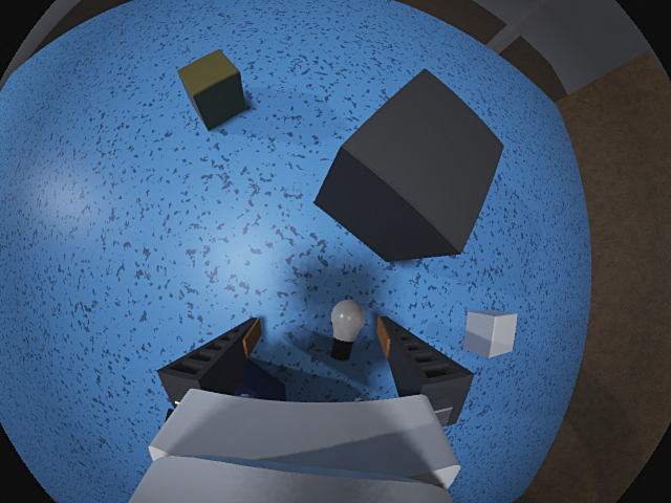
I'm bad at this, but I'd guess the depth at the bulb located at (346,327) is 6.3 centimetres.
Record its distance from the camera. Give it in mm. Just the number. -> 138
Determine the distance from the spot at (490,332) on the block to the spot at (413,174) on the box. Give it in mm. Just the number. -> 149
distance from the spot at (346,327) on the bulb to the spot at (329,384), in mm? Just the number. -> 54
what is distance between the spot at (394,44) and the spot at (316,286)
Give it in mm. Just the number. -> 292
